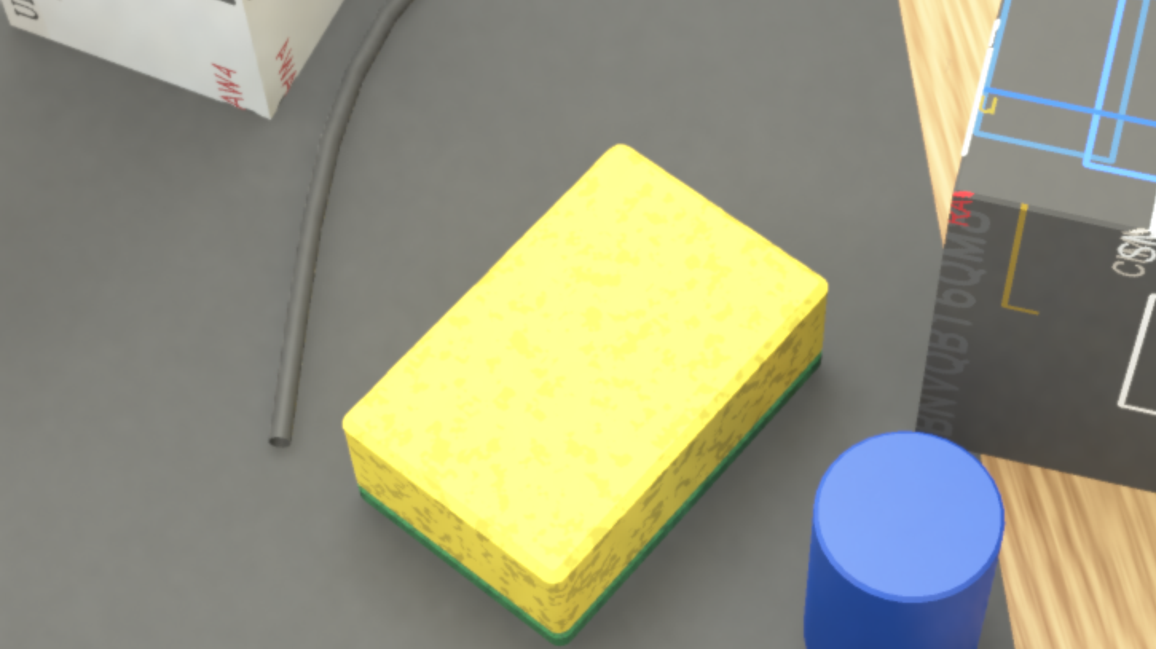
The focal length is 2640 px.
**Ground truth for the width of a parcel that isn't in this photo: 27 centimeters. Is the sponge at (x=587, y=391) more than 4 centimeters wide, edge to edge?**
Yes

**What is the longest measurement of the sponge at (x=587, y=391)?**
10 centimeters, roughly.

